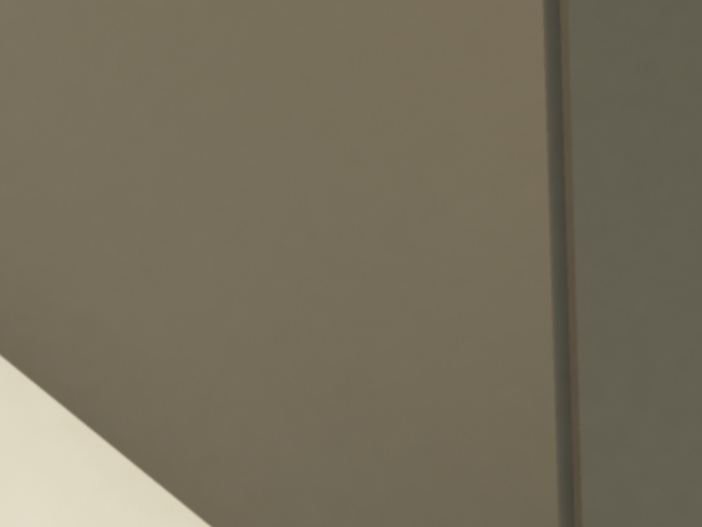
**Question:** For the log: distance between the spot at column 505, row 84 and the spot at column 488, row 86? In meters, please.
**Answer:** around 0.007 m

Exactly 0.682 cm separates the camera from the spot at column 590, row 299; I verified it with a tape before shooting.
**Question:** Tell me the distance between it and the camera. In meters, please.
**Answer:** That 0.682 cm doesn't fit this picture. I'd estimate 0.682 m.

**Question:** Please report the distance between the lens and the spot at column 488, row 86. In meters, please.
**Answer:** around 0.683 m

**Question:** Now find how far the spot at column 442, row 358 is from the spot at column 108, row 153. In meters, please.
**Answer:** around 0.147 m

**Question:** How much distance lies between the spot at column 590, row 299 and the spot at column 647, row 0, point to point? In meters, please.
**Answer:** around 0.056 m

